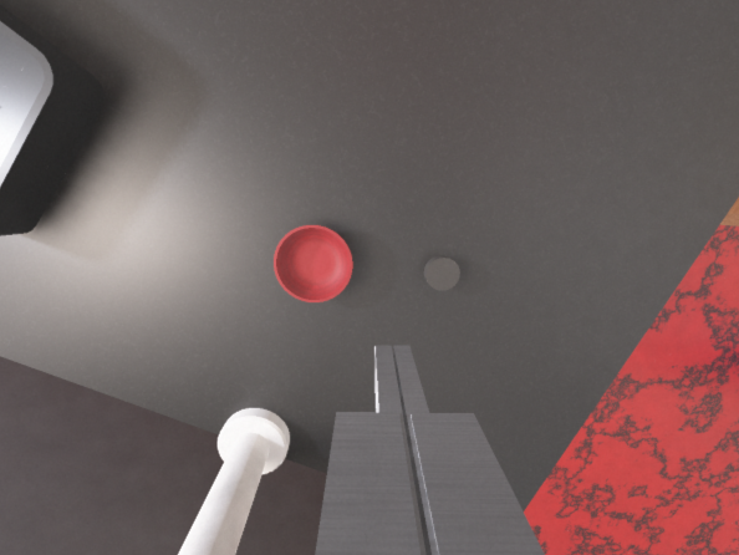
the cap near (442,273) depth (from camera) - 39.4 cm.
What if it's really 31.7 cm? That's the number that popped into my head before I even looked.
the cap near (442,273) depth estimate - 39.4 cm.
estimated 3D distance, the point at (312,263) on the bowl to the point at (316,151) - 12.5 cm.
